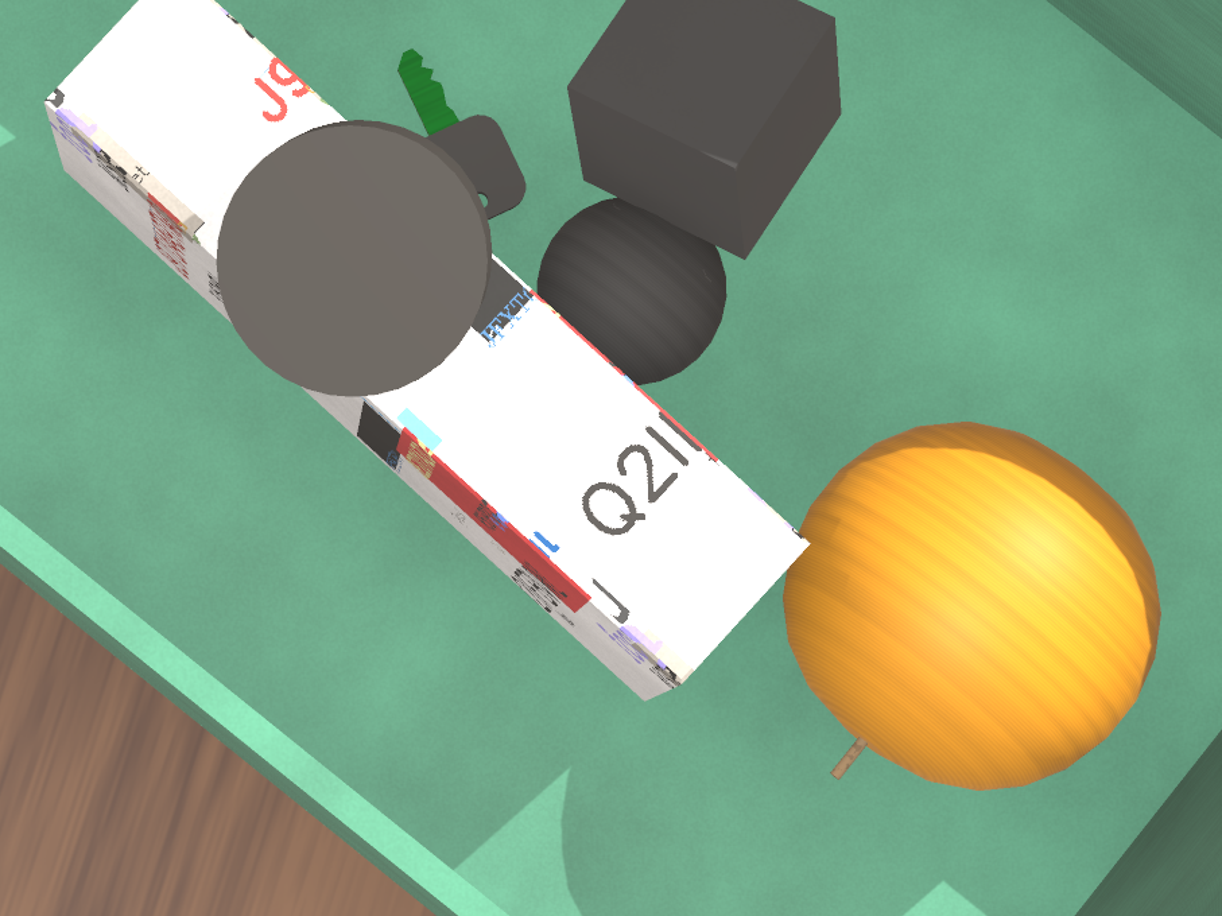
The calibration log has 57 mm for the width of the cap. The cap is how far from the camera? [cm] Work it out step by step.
True size ≈ 5.7 cm, as given
Edges: (256, 356), (453, 159)
Apparent size = √((453 − 256)² + (356 − 159)²) = 279 px
Focal length ≈ 4450 px
Depth = focal length × true size / apparent size = 4450 × 5.7 / 279 = 90.9 cm
